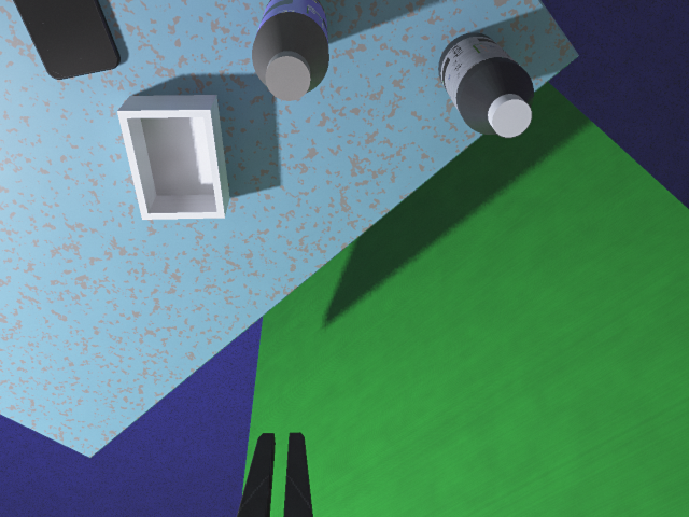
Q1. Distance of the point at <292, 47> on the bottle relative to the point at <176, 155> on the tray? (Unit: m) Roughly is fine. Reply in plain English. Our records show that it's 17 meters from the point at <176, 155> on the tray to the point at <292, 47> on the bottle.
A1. About 0.24 meters, going by the photo. Is 17 meters a typo?

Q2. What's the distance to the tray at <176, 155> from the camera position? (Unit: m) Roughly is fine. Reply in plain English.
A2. The camera is 0.59 meters from the tray at <176, 155>.

